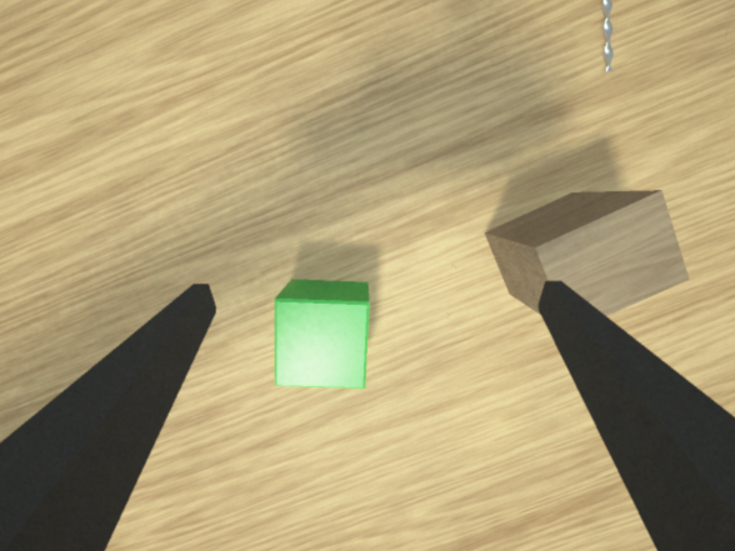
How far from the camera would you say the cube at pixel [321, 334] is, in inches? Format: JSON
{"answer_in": 6.9}
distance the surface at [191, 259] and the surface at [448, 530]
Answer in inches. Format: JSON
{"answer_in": 9.5}
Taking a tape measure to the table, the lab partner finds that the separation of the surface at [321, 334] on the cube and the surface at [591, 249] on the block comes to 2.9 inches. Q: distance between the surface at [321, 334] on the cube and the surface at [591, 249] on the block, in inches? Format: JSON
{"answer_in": 2.9}
